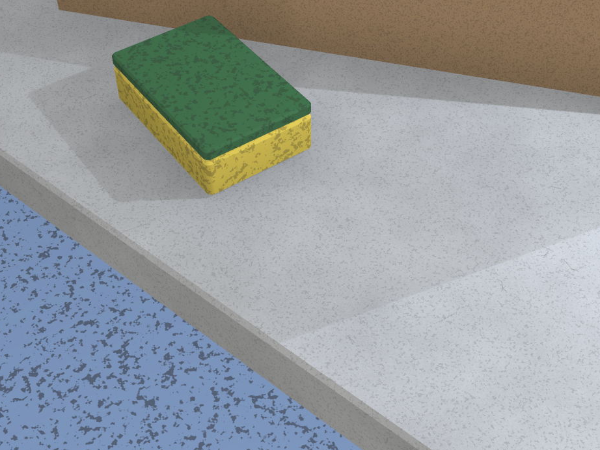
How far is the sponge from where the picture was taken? approx. 42.3cm
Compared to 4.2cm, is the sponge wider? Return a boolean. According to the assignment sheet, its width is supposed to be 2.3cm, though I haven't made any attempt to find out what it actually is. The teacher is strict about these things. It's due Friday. true
